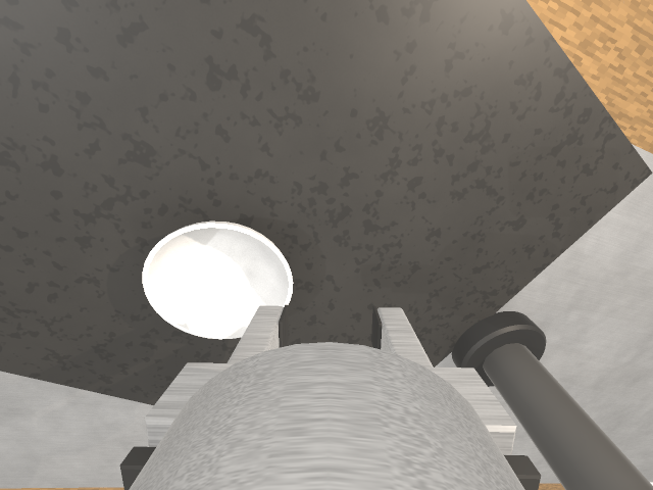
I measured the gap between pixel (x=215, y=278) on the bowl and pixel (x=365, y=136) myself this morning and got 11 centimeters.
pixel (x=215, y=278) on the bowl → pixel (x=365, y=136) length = 11 centimeters
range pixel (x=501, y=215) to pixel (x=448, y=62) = 9.2 centimeters
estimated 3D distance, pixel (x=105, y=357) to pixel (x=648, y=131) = 132.1 centimeters
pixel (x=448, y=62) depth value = 13.3 centimeters
